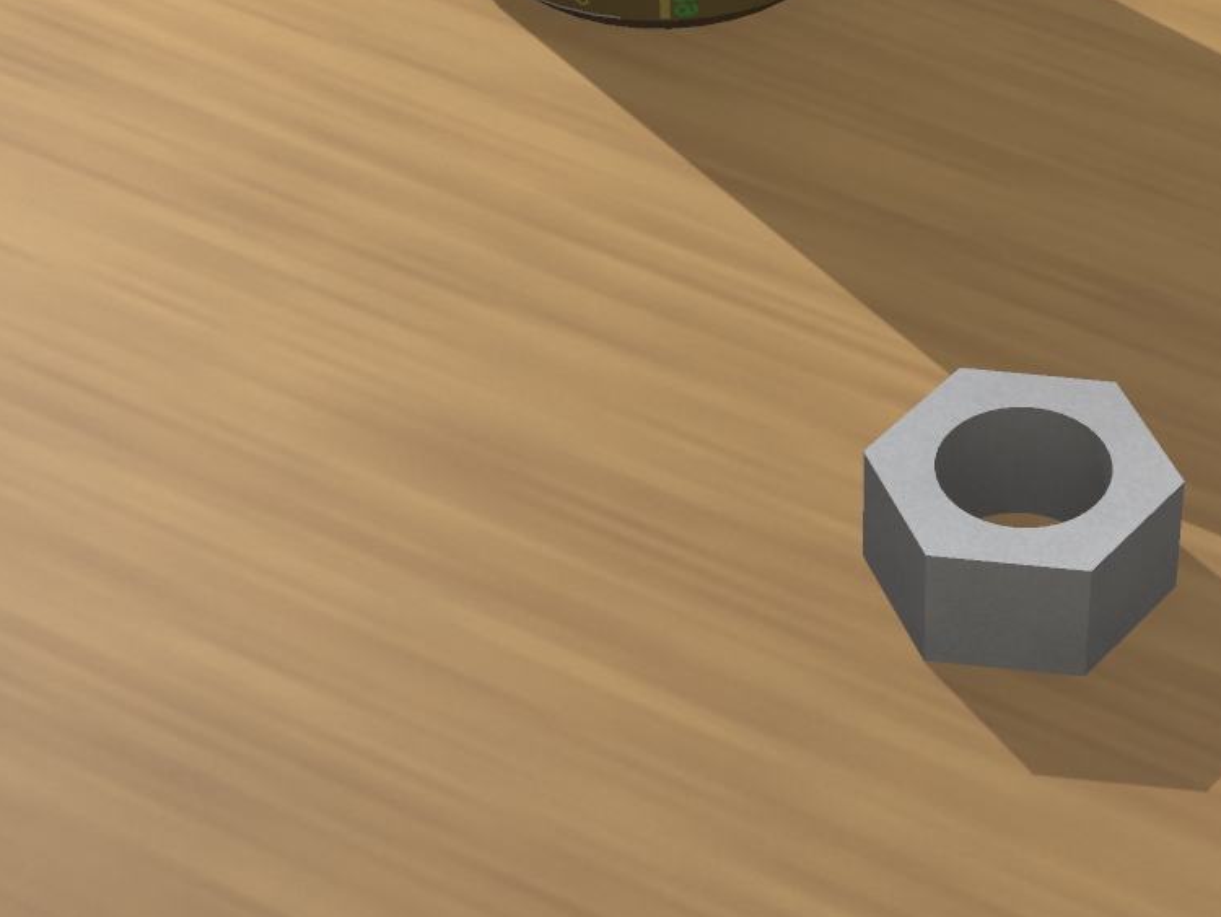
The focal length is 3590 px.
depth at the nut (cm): 51
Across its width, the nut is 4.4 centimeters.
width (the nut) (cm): 4.4
